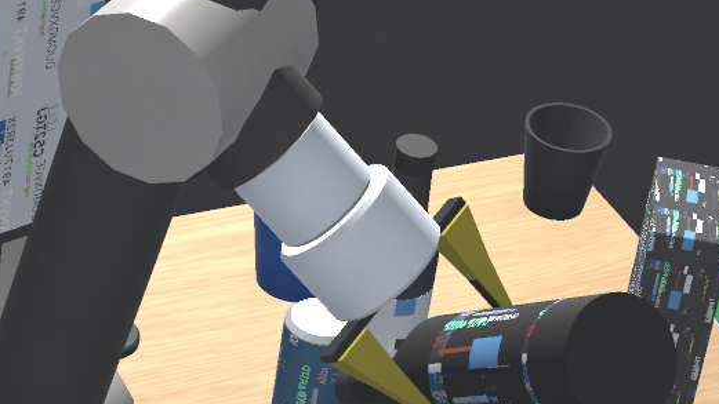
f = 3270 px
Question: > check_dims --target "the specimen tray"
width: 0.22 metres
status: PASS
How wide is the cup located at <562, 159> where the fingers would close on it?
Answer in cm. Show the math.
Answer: Distance from the camera ≈ 267.0 cm
Opposite edges: (525, 161), (601, 163)
Size in the image = √((601 - 525)² + (163 - 161)²) = 76 px
Physical size = distance from the camera · size in the image / focal length = 267.0 · 76 / 3270 = 6.2 cm
